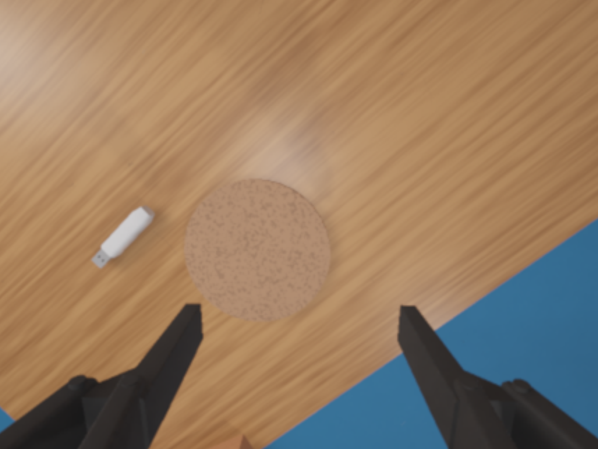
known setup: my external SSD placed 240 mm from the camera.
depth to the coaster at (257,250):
228 mm.
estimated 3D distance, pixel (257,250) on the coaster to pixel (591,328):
220 mm.
